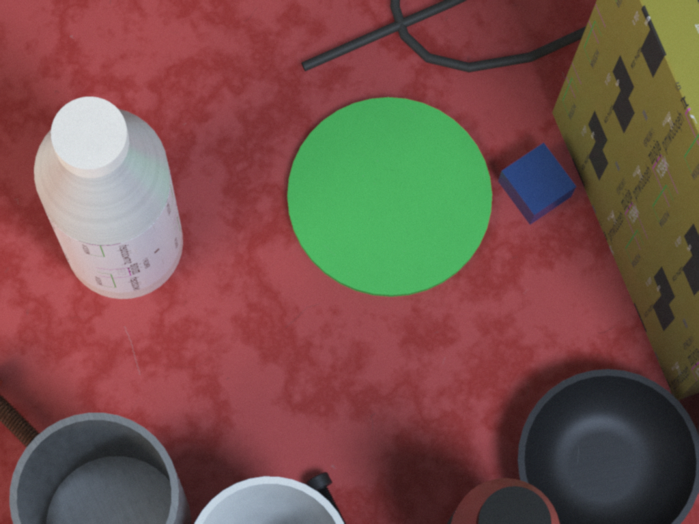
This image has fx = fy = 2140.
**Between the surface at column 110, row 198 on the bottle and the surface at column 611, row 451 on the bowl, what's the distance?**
Somewhere around 0.279 meters.

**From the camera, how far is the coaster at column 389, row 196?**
Depth: 1.027 meters.

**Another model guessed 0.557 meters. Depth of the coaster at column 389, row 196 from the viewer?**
1.027 meters from the camera.

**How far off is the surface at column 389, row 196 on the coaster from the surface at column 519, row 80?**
Looks like 0.088 meters.

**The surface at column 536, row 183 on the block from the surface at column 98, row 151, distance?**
I'd say 0.254 meters.

